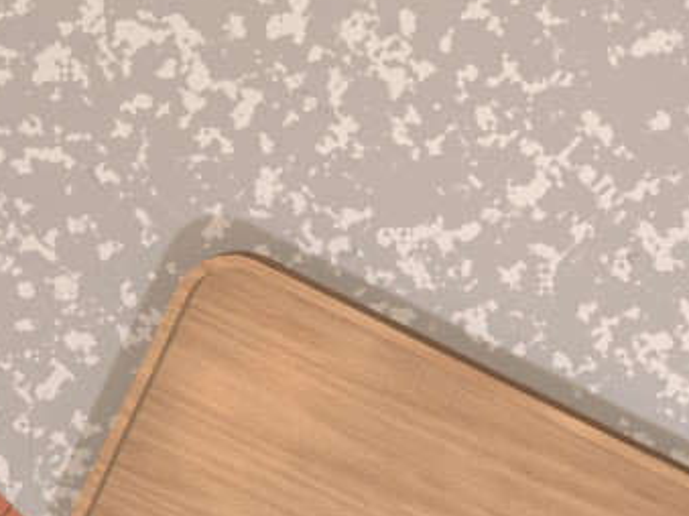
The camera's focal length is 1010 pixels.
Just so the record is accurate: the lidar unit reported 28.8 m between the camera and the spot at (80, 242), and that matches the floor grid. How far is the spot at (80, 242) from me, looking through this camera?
About 28.8 cm, going by the photo. Is 28.8 m a typo?
